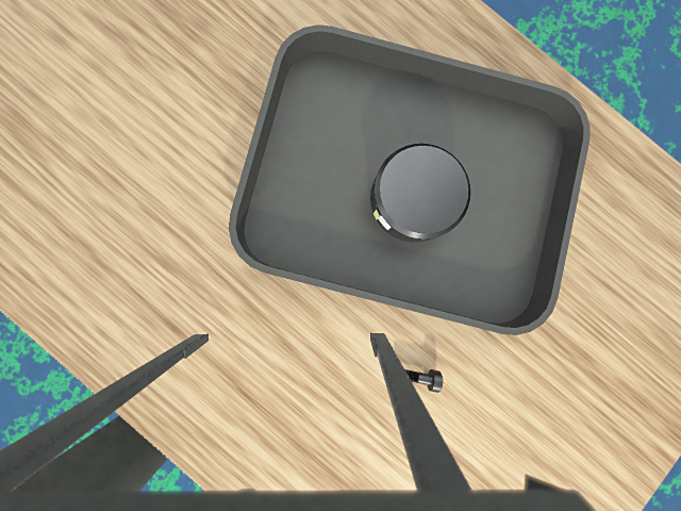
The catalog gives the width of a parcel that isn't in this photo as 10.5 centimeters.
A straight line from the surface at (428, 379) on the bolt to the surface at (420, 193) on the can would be 16.7 centimeters long.
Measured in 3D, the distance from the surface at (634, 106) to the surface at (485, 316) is 128.7 centimeters.
